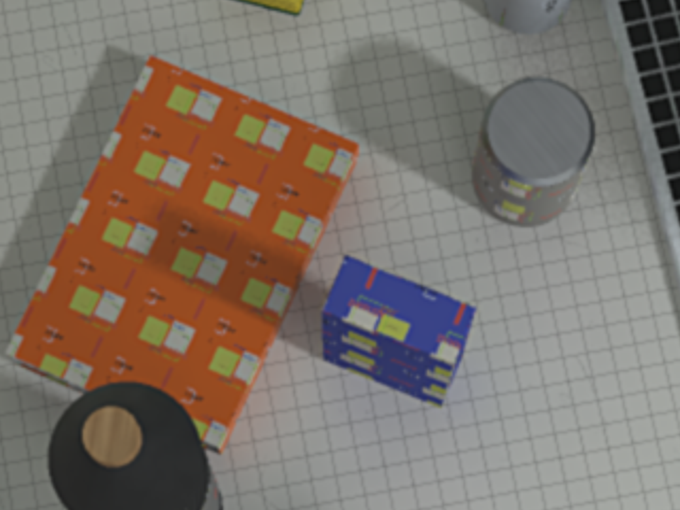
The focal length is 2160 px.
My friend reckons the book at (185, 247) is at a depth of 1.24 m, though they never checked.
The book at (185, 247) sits 1.46 m from the camera.
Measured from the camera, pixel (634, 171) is 1.51 m away.
